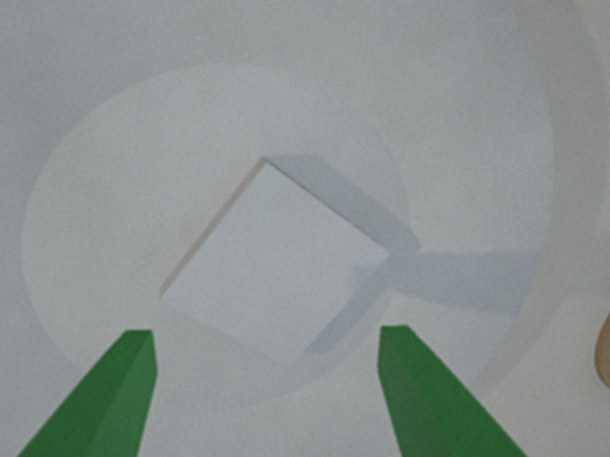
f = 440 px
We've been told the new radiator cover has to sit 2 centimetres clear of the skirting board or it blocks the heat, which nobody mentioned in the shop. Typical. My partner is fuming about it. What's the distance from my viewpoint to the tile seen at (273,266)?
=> 16 centimetres
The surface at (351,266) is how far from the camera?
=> 17 centimetres
